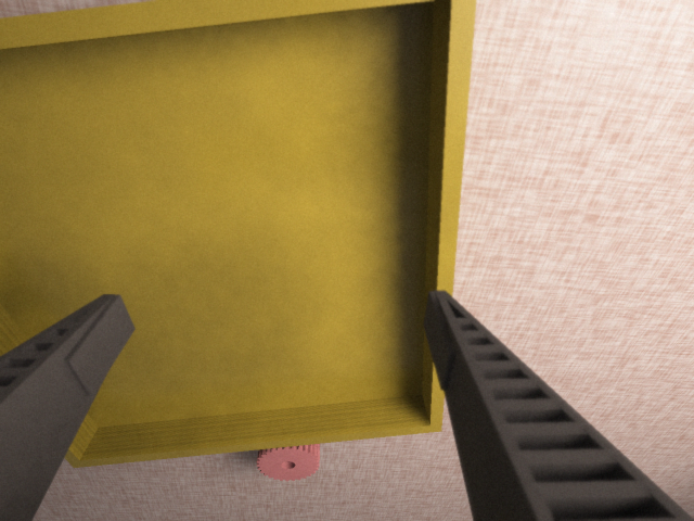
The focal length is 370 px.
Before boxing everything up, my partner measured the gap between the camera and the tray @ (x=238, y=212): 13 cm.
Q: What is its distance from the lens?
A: 13 cm
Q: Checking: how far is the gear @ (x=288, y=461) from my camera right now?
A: 19.8 cm
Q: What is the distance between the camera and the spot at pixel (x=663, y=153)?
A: 12.8 cm
